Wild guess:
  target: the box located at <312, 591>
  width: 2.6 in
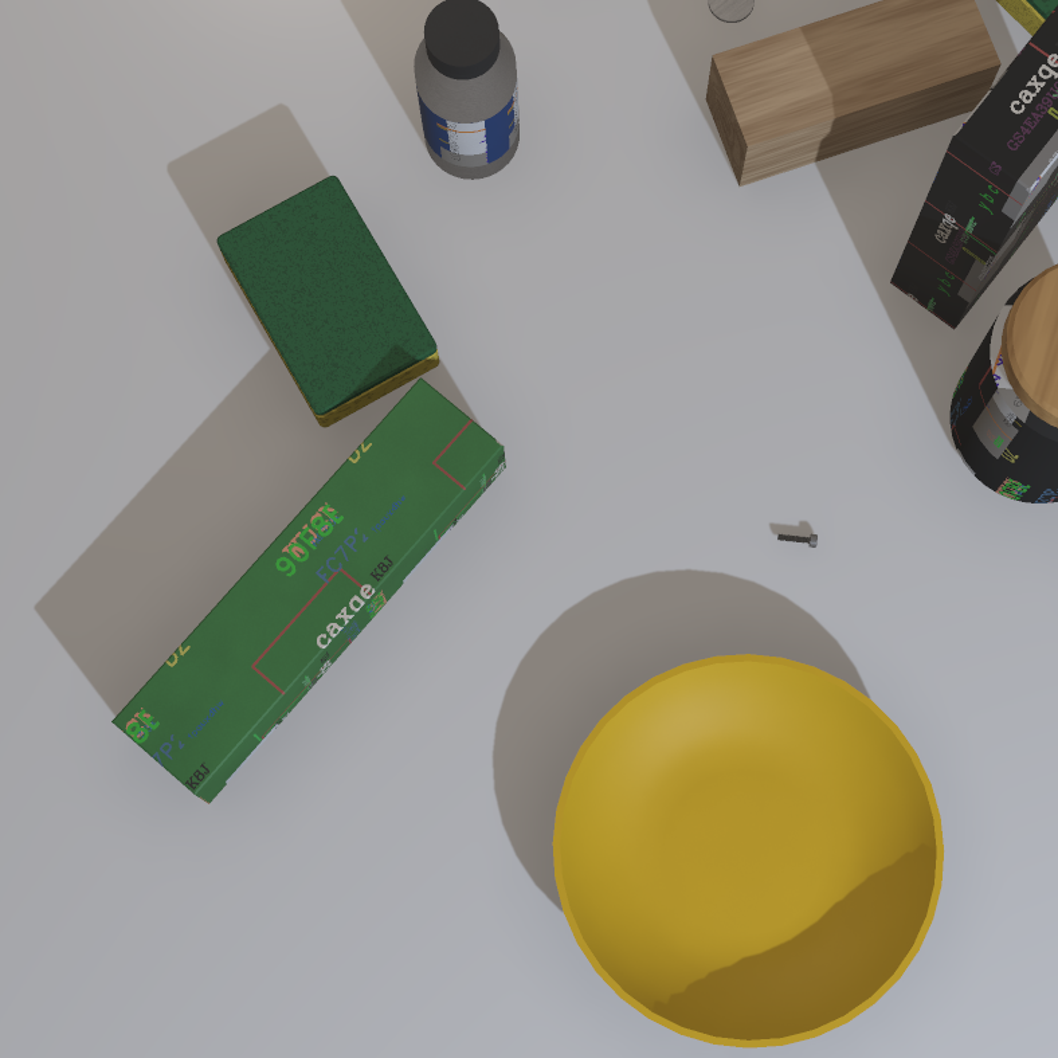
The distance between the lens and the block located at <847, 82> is 37.8 in.
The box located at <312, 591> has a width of 2 in.
